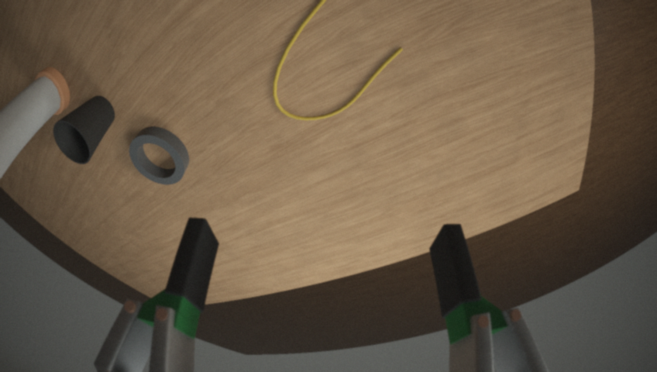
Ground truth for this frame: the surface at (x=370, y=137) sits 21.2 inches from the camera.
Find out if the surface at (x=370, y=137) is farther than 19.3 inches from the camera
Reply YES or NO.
YES.

